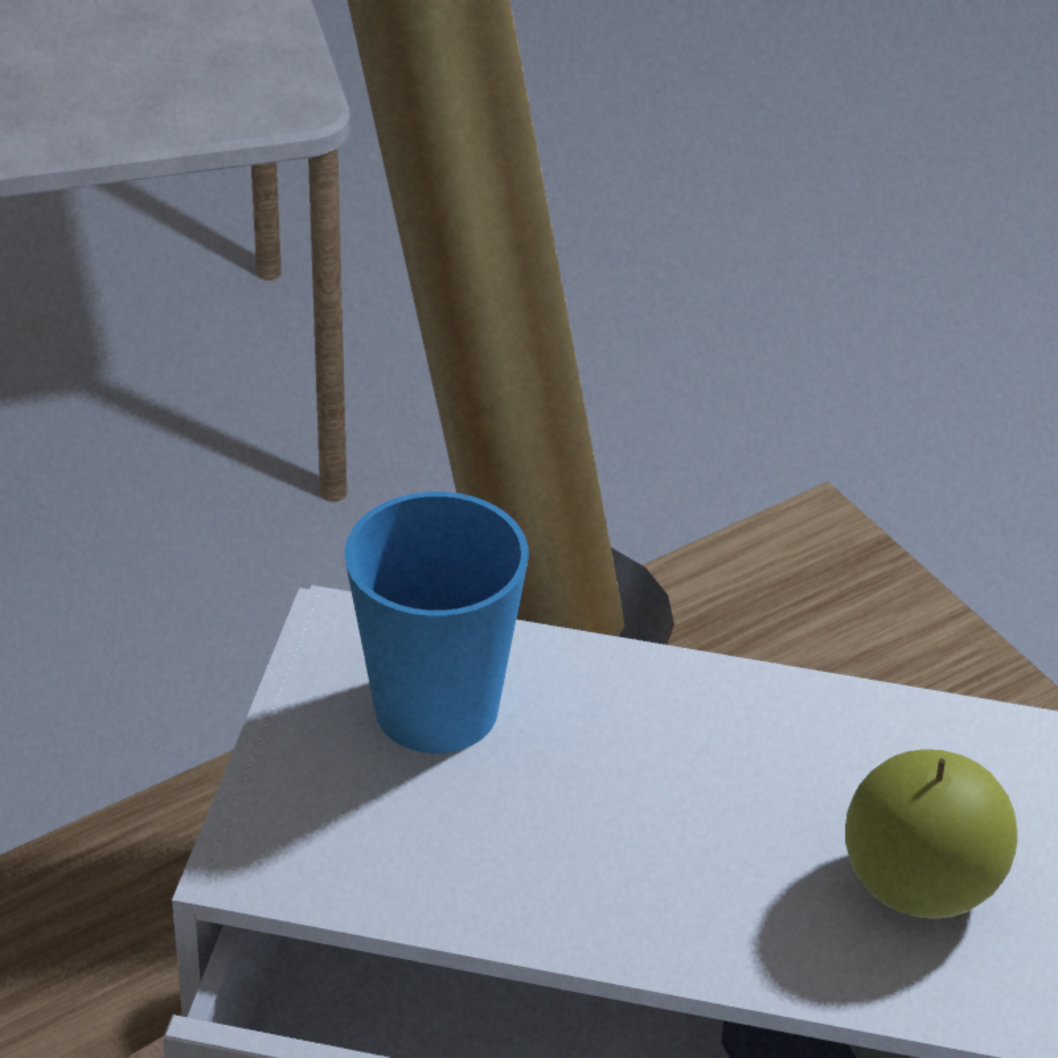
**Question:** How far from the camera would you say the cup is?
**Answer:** 124 cm

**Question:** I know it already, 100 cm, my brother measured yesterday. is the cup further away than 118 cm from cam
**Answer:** no

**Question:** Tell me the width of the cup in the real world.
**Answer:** 5 cm

